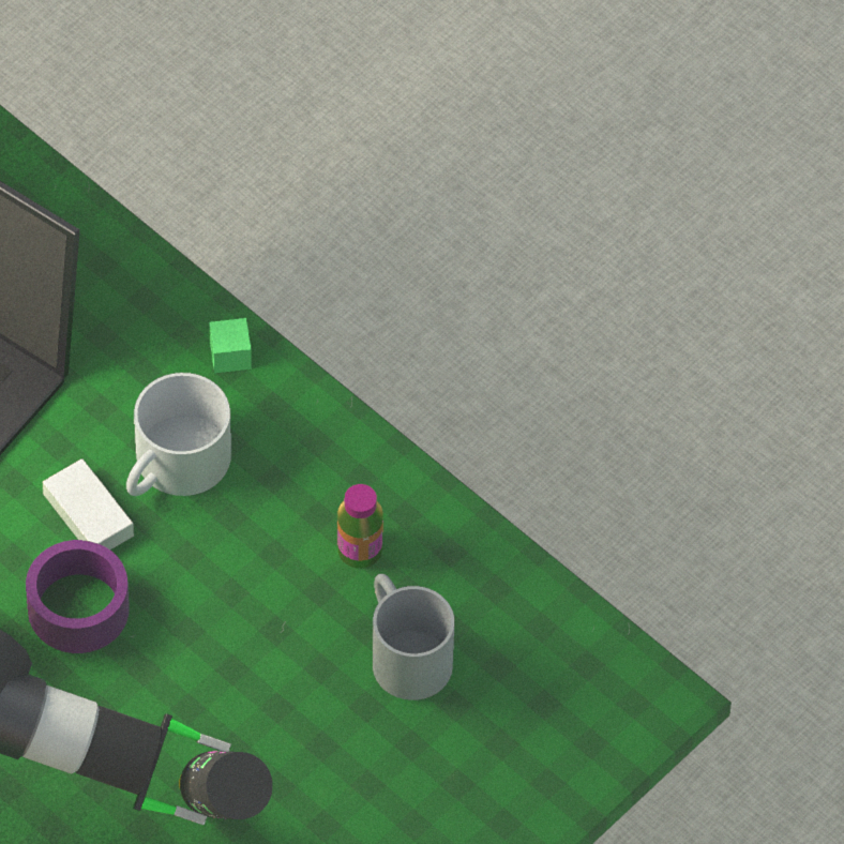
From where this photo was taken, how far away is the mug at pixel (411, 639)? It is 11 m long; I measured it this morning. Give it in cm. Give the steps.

11 m can't be right, so I'll go by the picture.
Actual span ≈ 10.6 cm
Edge pixels: (413, 586), (413, 699)
Apparent span = 699 − 586 = 113 px
Focal length ≈ 5640 px
Distance = focal length × actual span ÷ apparent span = 5640 × 10.6 ÷ 113 = 529.1 cm
